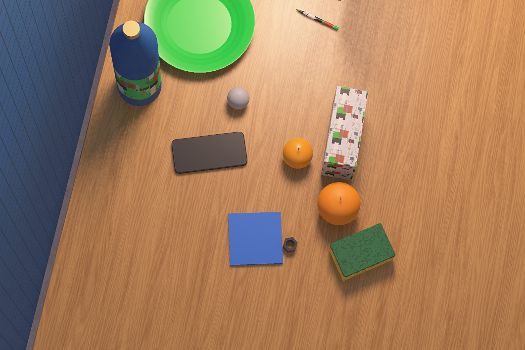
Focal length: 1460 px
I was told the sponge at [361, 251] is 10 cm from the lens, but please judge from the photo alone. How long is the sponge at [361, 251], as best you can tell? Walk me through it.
Distance from the camera: about 280.9 cm
Edge pixels: (335, 263), (388, 240)
Size in the image = sqrt((388 - 335)^2 + (263 - 240)^2) = 58 px
Actual size = distance from the camera * size in the image / focal length = 280.9 * 58 / 1460 = 11.2 cm
